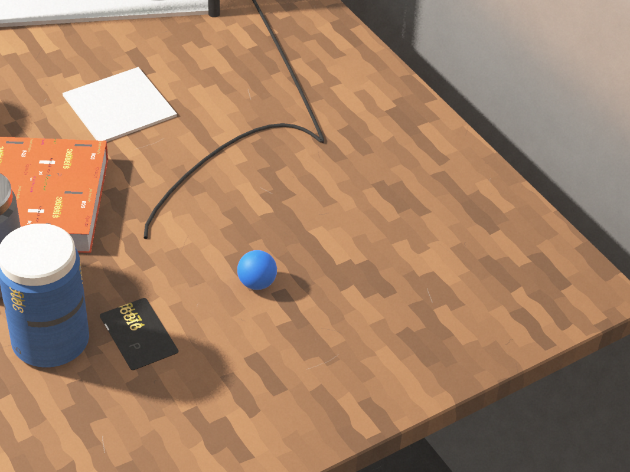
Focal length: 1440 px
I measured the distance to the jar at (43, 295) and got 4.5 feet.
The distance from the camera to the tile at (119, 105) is 5.7 feet.
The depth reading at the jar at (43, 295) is 4.5 feet.
